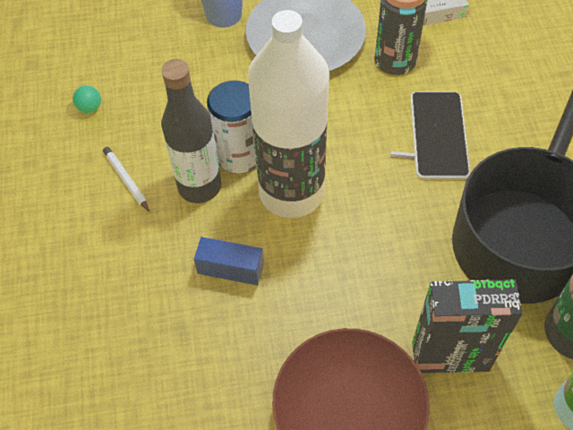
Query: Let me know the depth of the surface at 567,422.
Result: I'd estimate 87.9 centimeters.
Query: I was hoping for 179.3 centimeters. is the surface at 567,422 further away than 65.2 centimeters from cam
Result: Yes.
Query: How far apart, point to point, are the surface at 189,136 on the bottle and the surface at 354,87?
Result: approx 31.9 centimeters
